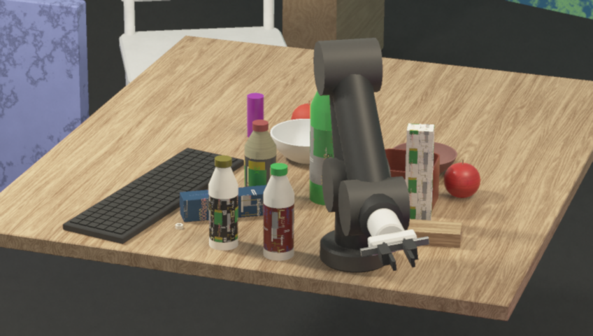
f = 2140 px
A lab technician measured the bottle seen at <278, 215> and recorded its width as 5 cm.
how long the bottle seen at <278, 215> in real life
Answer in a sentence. The overall length of the bottle seen at <278, 215> works out to 17 cm.
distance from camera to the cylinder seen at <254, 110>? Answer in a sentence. The distance from the camera to the cylinder seen at <254, 110> is 409 cm.
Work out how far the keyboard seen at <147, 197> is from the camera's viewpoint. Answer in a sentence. Relative to the camera, the keyboard seen at <147, 197> sits at a depth of 379 cm.
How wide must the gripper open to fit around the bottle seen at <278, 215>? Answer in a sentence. The bottle seen at <278, 215> measures 5 cm across.
